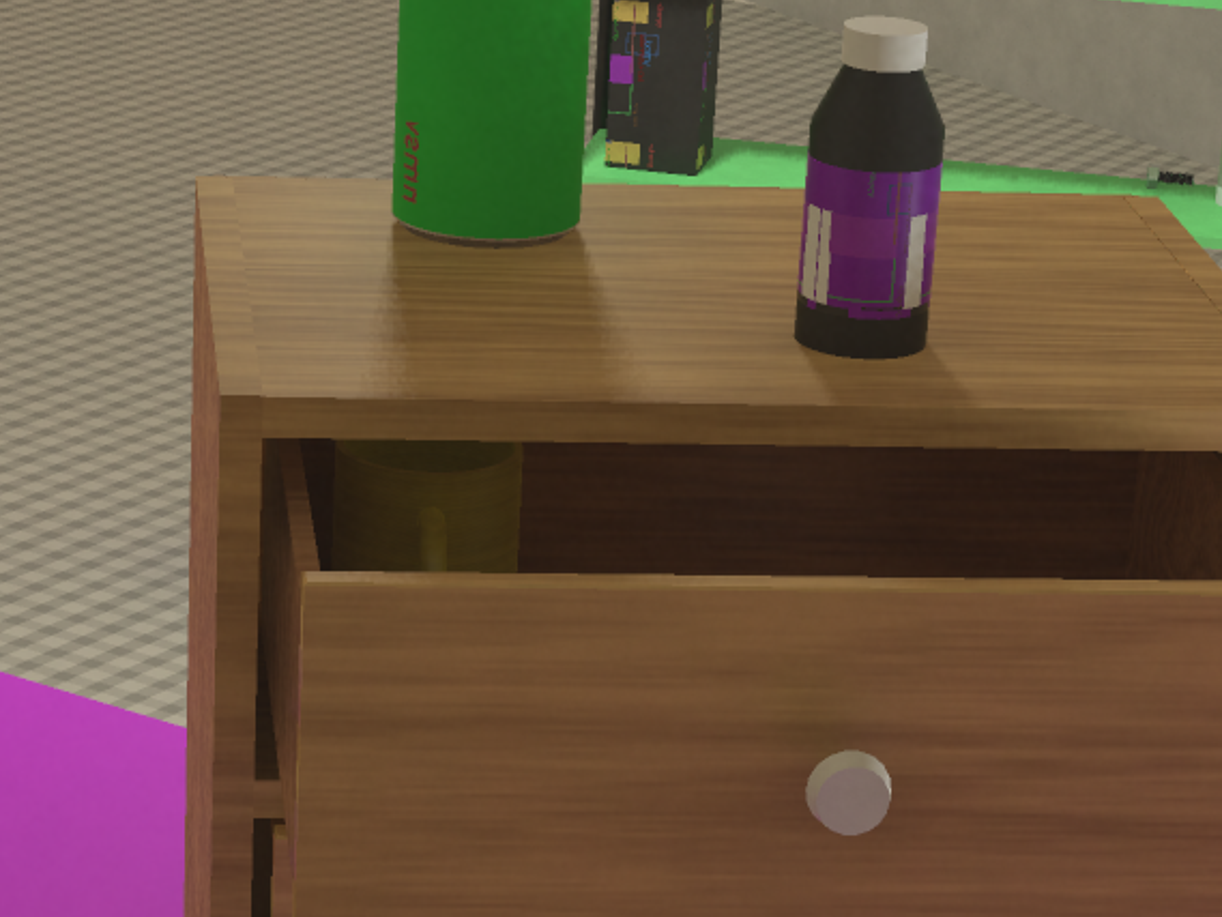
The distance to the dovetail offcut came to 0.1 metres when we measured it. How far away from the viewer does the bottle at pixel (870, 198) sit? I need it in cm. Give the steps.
True span ≈ 4.8 cm
Endpoints: (805, 182), (940, 193)
Apparent span = √((940 − 805)² + (193 − 182)²) = 135 px
Focal length ≈ 4290 px
Distance from the camera = focal length × true span / apparent span = 4290 × 4.8 / 135 = 152.5 cm
